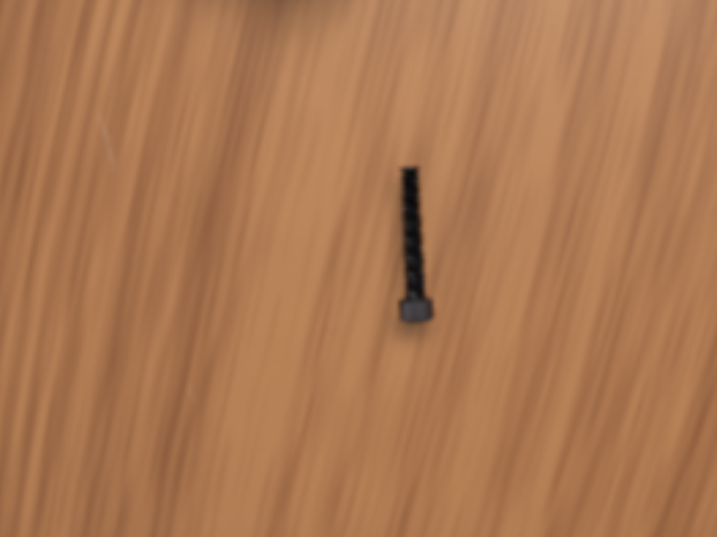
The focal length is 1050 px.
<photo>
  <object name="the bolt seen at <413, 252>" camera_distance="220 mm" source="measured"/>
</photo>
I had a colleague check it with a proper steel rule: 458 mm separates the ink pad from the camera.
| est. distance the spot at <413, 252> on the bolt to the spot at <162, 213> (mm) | 56 |
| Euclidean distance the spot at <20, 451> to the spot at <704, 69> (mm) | 179 |
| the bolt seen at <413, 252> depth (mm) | 220 |
